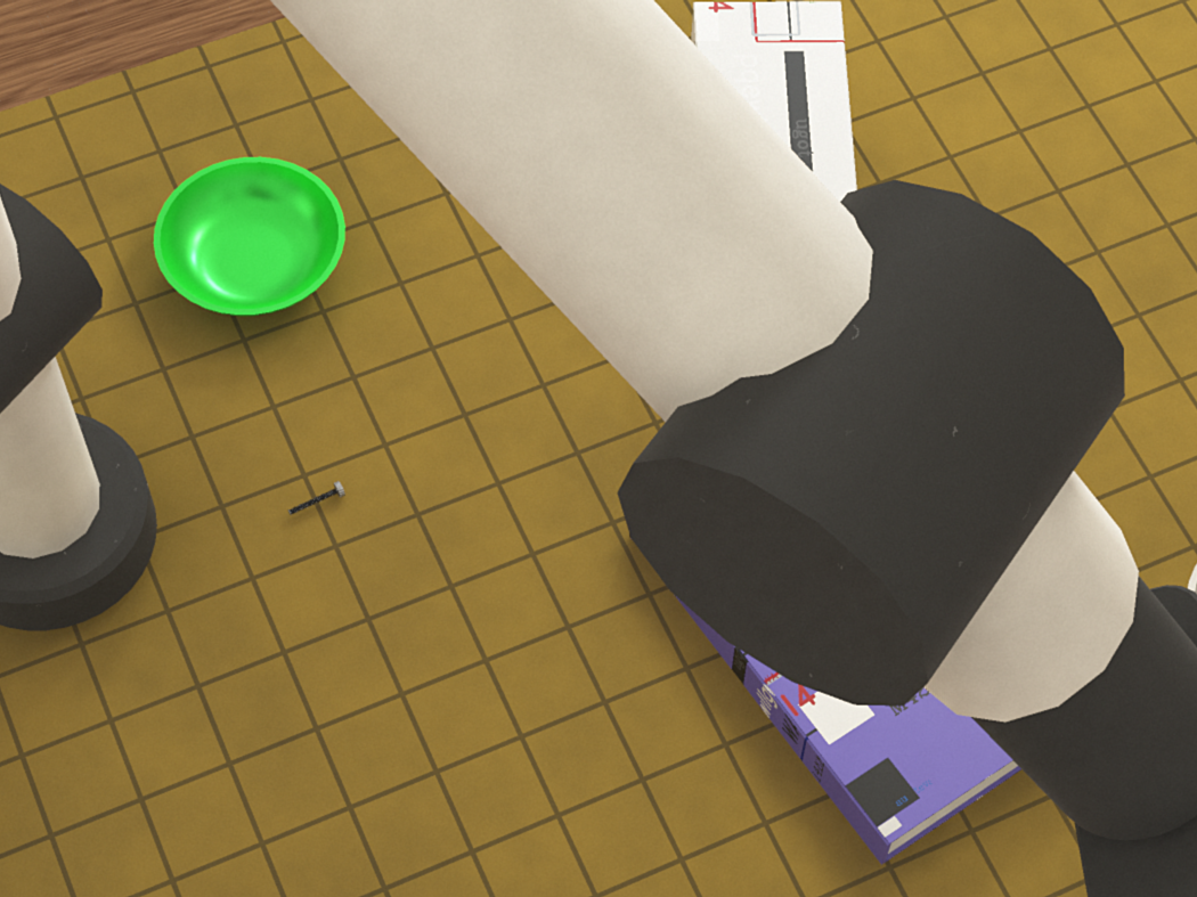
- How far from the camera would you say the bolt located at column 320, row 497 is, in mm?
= 1122
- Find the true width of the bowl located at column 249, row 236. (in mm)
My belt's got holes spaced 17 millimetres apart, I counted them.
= 89
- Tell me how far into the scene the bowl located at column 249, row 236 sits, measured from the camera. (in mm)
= 1189
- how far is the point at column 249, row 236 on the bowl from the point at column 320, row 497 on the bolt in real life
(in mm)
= 147
